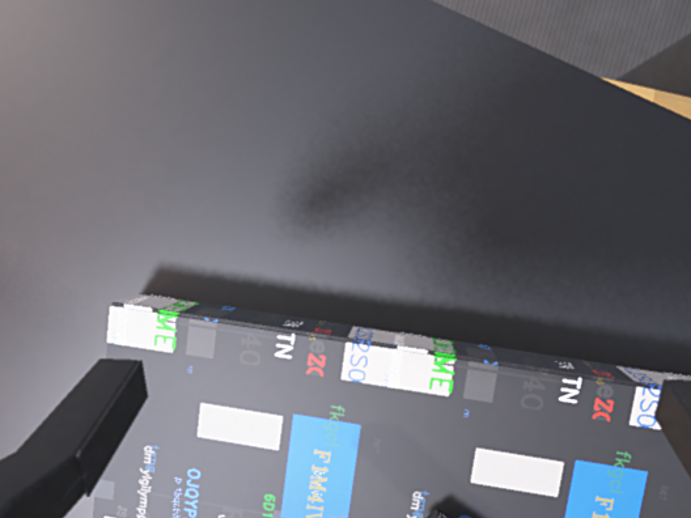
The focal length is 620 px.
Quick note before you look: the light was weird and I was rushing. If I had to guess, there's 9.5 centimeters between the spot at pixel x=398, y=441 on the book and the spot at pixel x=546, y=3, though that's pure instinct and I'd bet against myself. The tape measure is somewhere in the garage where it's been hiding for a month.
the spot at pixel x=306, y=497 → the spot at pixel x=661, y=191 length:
13.8 centimeters.
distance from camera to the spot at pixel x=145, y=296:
19.9 centimeters.
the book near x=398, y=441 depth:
17.6 centimeters.
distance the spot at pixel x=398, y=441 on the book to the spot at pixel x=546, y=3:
101.7 centimeters.
